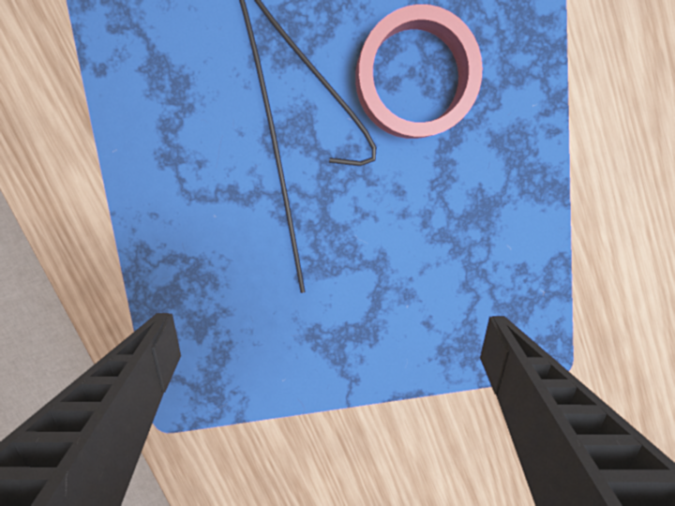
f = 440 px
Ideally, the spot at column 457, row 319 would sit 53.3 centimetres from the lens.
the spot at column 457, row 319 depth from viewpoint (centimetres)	40.5
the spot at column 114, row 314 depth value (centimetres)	38.1
